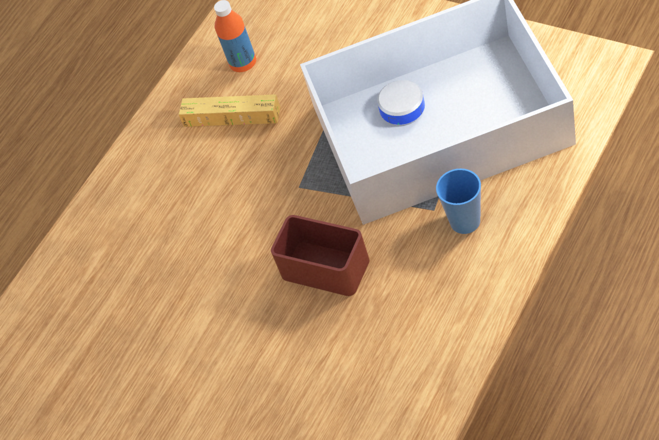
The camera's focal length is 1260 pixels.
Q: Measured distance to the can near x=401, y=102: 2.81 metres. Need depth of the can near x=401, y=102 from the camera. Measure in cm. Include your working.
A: Distance from the camera ≈ 281.0 cm (your figure)
Answer: 281.0 cm
